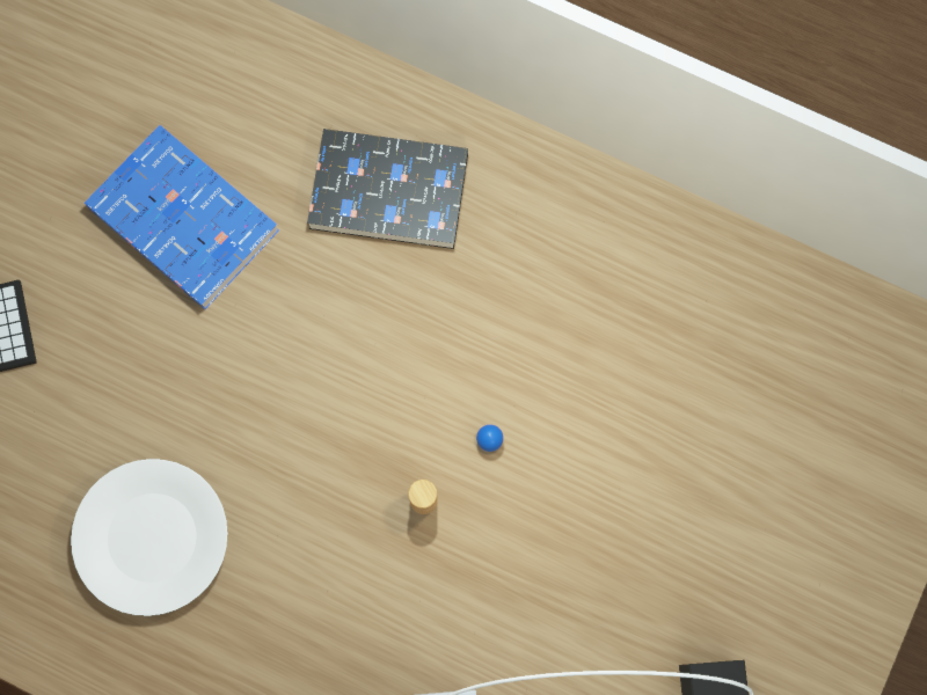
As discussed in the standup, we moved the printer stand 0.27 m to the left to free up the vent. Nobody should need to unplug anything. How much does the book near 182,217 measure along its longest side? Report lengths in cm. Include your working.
Distance from the camera ≈ 220.5 cm
Edge pixels: (121, 163), (243, 269)
Span in pixels = √((243 − 121)² + (269 − 163)²) = 162 px
Focal length ≈ 1470 px
True span = distance from the camera × span in pixels ÷ focal length = 220.5 × 162 ÷ 1470 = 24.3 cm
